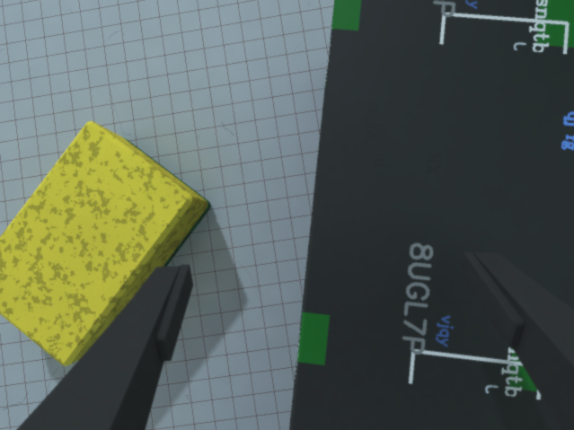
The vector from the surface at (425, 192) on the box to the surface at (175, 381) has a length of 15 cm.
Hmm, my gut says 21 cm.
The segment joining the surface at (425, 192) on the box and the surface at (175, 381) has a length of 15 cm.
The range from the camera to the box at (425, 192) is 13 cm.
